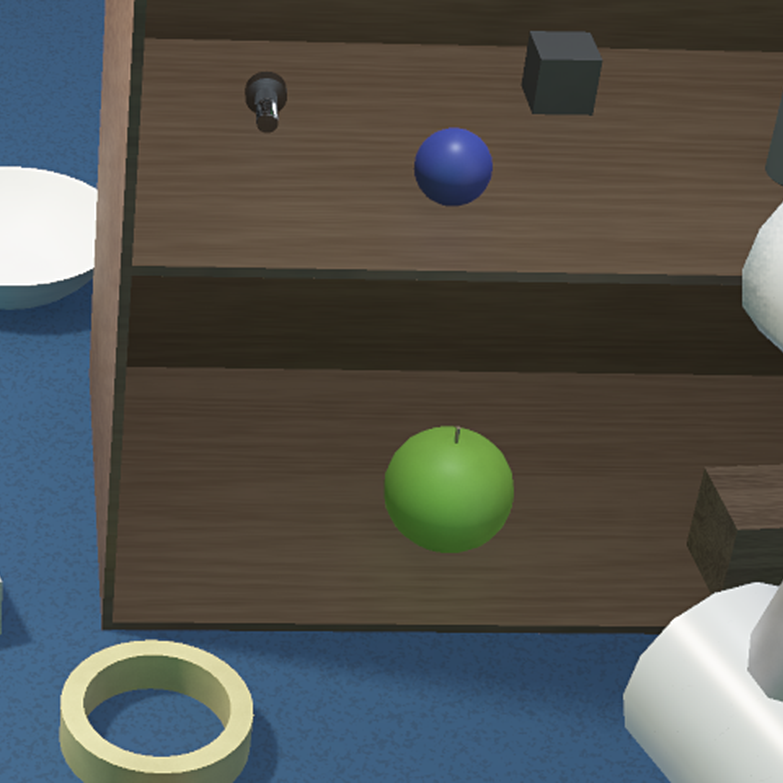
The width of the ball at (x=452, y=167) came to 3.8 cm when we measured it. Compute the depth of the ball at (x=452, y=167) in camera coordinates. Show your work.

Actual size ≈ 3.8 cm (as stated)
Edges: (415, 168), (491, 168)
Apparent size = 491 - 415 = 76 px
Focal length ≈ 2330 px
Distance = focal length × actual size / apparent size = 2330 × 3.8 / 76 = 116.5 cm
